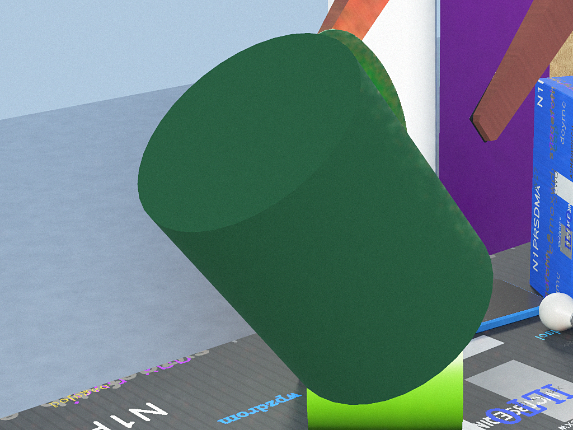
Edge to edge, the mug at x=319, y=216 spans 70 millimetres.
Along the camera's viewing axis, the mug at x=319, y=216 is 356 millimetres out.
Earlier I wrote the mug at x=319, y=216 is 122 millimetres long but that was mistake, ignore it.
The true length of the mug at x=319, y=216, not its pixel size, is 112 millimetres.
